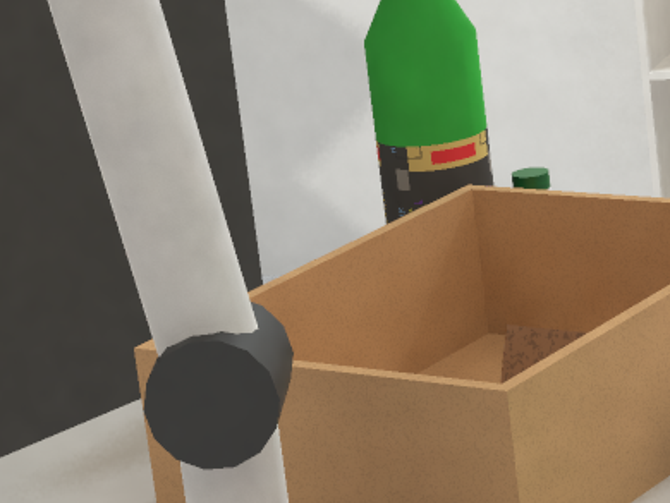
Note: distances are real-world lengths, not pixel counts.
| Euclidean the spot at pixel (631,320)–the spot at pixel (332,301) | 1 foot |
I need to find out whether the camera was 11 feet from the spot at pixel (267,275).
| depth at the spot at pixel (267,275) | 16.3 feet |
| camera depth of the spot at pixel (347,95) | 15.8 feet |
